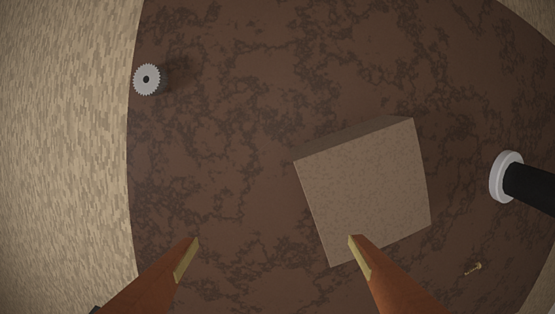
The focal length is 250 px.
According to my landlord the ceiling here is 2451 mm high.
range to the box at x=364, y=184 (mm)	226
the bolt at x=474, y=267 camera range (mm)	330
